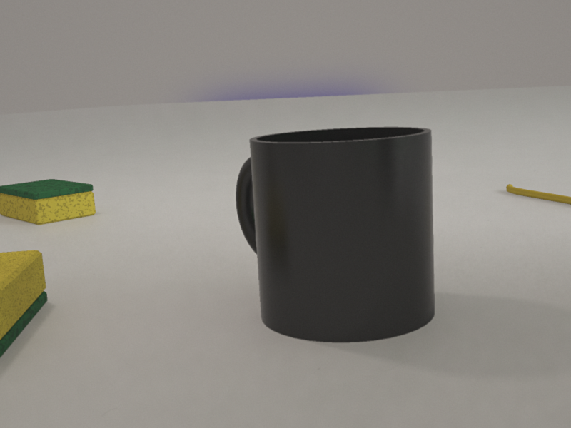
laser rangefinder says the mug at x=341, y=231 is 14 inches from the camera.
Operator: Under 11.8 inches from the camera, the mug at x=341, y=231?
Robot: no
